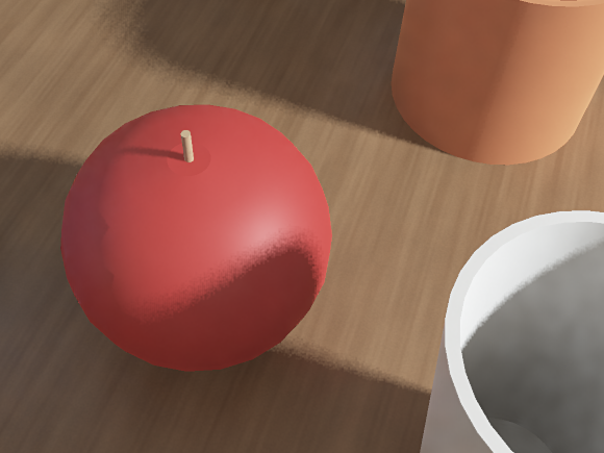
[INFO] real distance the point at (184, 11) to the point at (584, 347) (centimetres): 23.8
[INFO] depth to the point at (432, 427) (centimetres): 17.9
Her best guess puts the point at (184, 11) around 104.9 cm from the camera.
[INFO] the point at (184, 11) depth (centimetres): 34.9
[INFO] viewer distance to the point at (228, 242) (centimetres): 19.6
